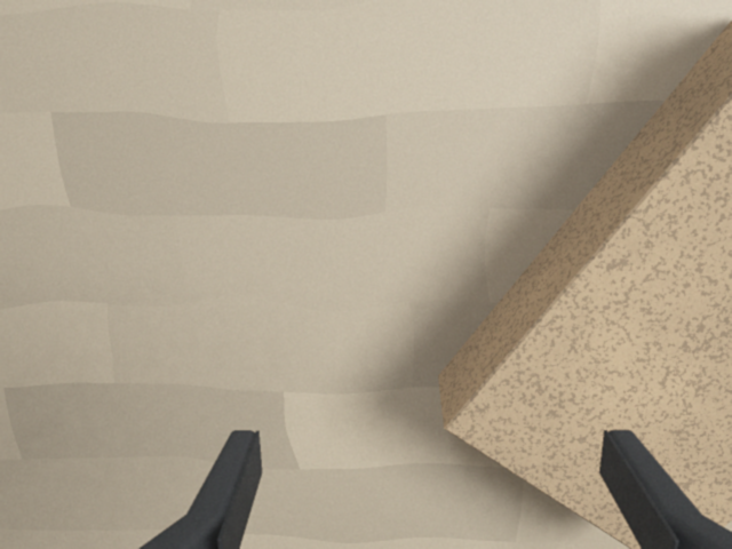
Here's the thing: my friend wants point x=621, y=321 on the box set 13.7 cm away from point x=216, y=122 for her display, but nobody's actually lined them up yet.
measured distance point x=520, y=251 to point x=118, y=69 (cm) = 16.8
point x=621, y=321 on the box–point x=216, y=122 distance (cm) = 16.2
